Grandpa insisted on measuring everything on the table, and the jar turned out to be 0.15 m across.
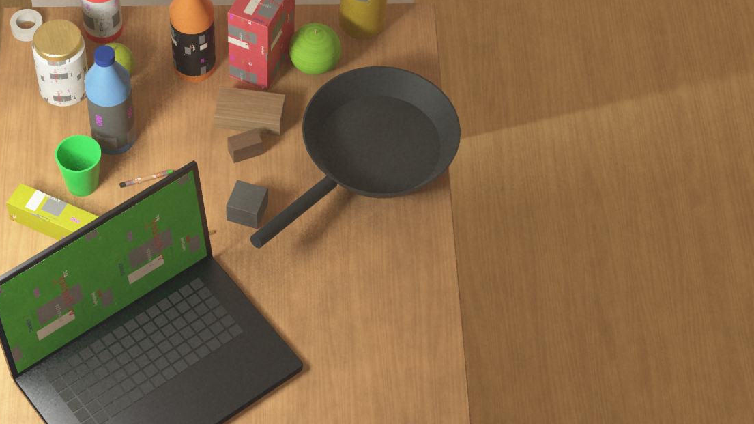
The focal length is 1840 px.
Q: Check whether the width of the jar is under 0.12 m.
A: no
